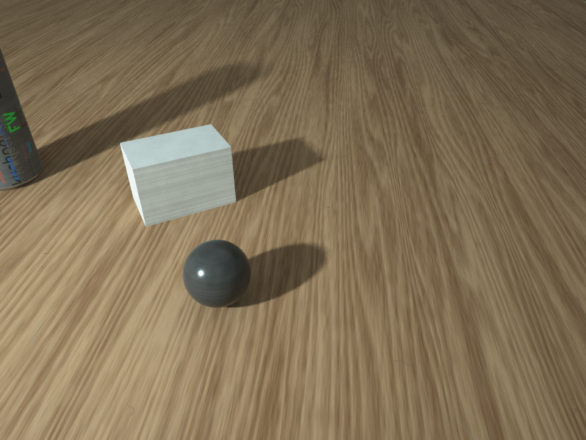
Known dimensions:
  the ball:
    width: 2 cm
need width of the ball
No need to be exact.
2 cm.

